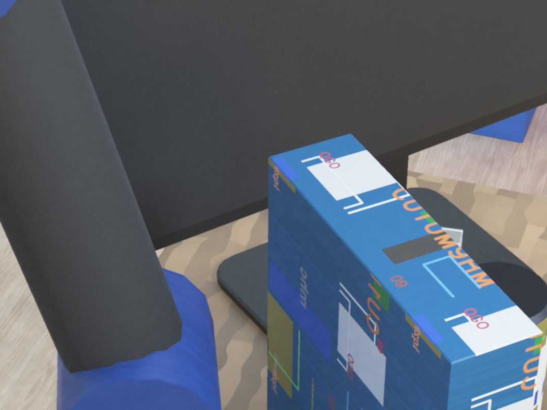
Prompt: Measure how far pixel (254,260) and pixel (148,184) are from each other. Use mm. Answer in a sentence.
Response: I get 227 millimeters.

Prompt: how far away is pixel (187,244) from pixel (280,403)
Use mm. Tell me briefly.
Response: Around 370 millimeters.

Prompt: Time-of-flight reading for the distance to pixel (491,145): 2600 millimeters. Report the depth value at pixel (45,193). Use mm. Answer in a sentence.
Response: It's 834 millimeters away.

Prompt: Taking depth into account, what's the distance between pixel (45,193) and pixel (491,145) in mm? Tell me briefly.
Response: Straight line: 1819 millimeters.

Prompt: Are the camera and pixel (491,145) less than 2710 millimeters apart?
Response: yes

